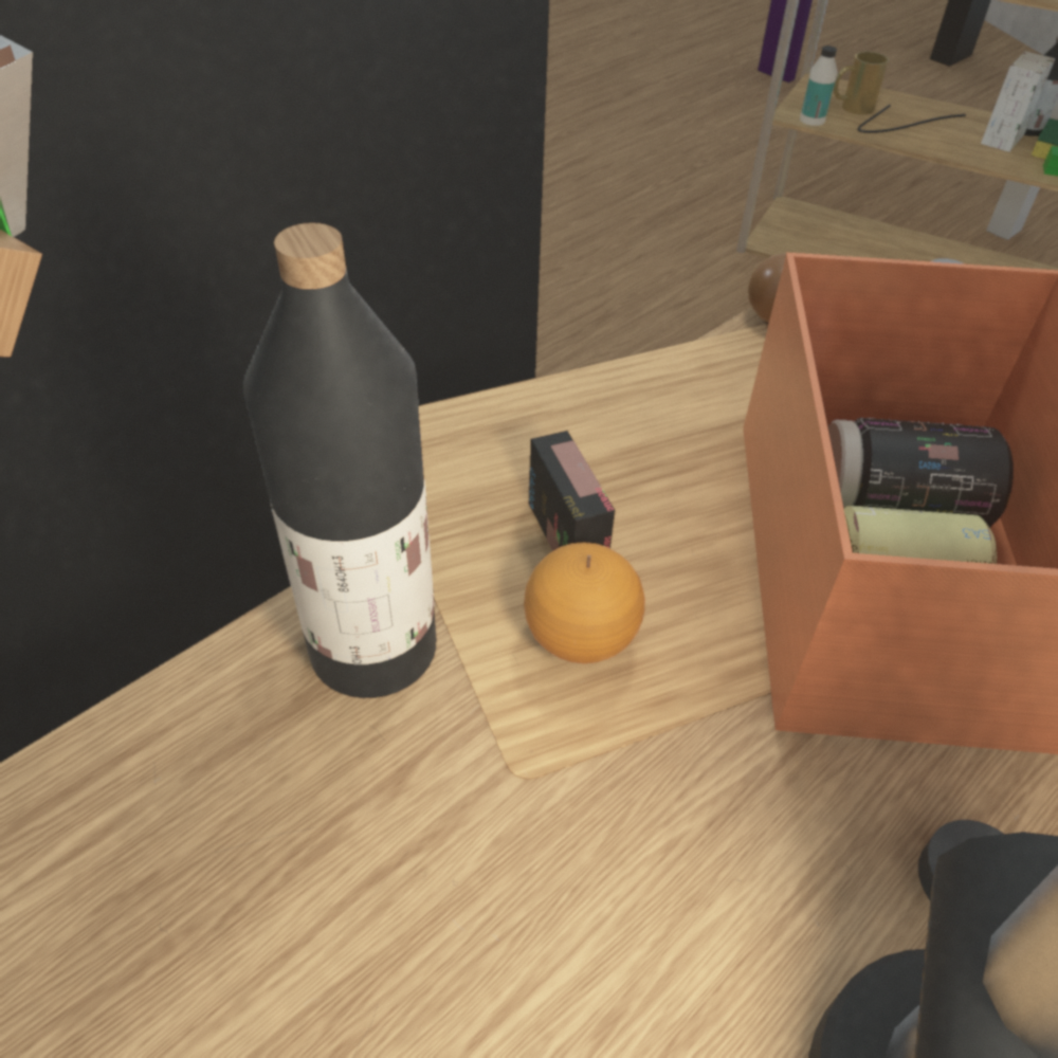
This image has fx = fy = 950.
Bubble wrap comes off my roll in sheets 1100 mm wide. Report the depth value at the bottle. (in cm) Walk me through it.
Physical size ≈ 8.5 cm
Endpoints: (264, 479), (421, 441)
Apparent size = √((421 − 264)² + (479 − 441)²) = 162 px
Depth = focal length × physical size ÷ apparent size = 950 × 8.5 ÷ 162 = 49.8 cm
